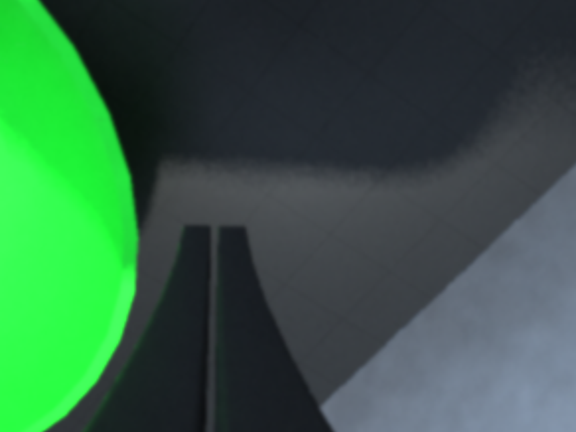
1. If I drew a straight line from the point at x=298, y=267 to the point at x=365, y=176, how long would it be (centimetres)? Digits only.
3.6
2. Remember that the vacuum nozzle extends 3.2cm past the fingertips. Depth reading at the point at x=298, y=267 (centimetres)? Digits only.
19.6
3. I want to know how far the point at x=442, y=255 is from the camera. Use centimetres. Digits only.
19.5
